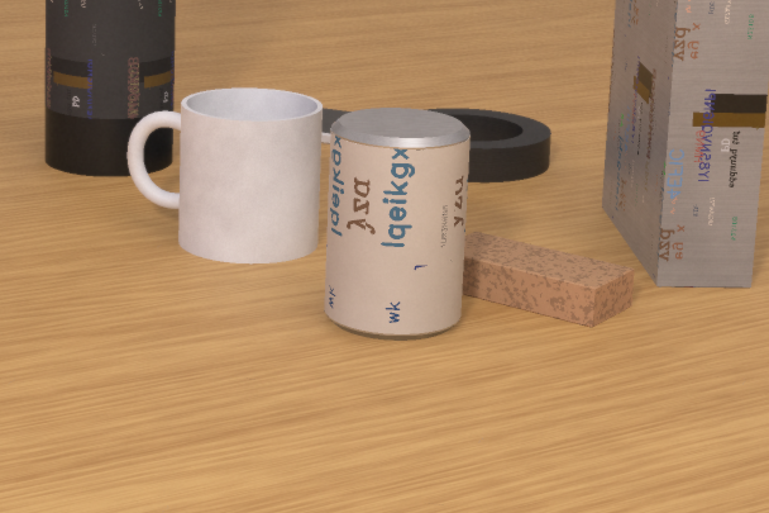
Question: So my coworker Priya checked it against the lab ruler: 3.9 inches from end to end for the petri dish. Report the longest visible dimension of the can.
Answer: 4.9 inches.

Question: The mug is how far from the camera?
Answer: 45.9 inches.

